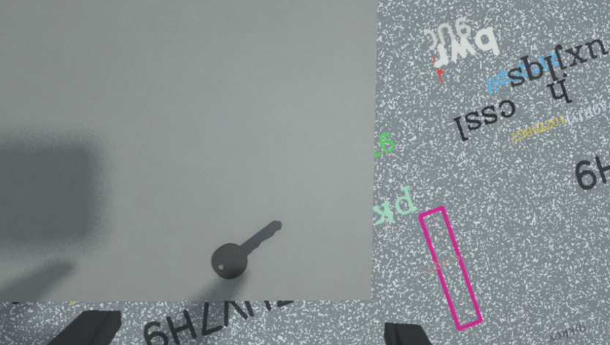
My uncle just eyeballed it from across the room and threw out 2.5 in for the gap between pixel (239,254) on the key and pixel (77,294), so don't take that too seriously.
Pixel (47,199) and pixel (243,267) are 5.3 in apart.
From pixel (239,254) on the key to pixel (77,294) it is 4.3 in.
